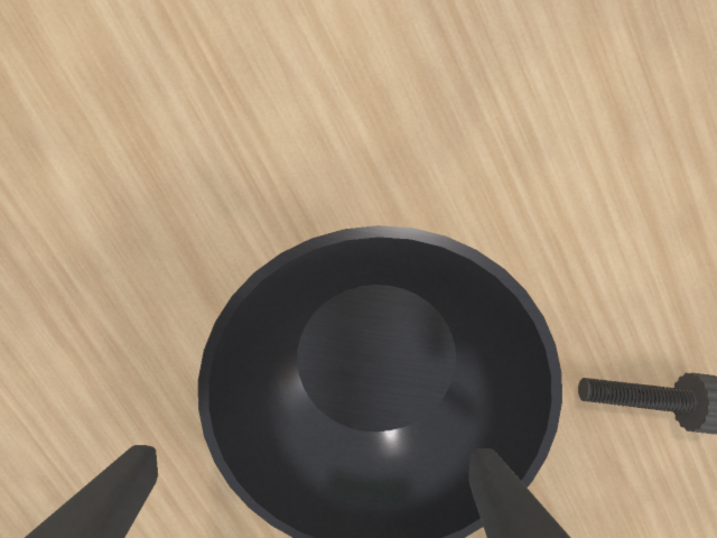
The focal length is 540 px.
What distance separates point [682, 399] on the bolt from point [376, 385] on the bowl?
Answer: About 9.9 centimetres apart.
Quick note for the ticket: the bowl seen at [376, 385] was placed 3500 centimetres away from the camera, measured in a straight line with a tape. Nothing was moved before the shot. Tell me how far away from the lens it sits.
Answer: I think there's been a mix-up: it looks like 18.3 centimetres, not 3500 centimetres.
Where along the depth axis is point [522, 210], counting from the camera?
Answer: Somewhere near 17.2 centimetres.
